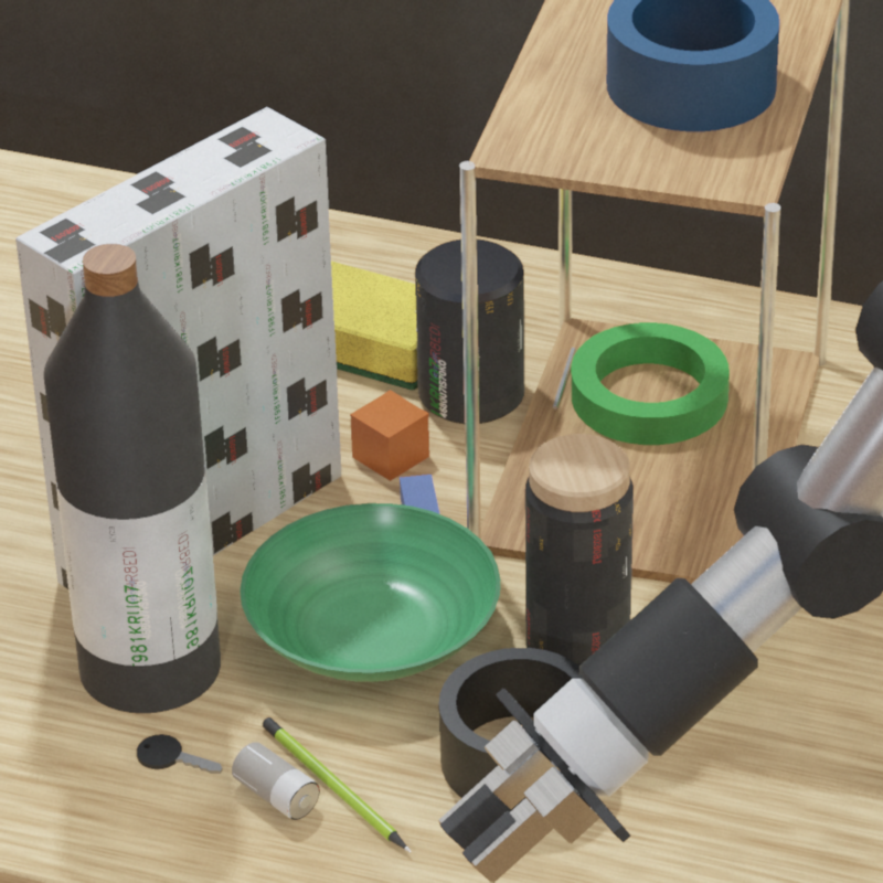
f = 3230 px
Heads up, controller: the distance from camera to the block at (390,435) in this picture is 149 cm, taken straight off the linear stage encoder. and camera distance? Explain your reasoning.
Depth ≈ 149.0 cm, as given
No estimate is needed, so the answer is 149.0 cm.
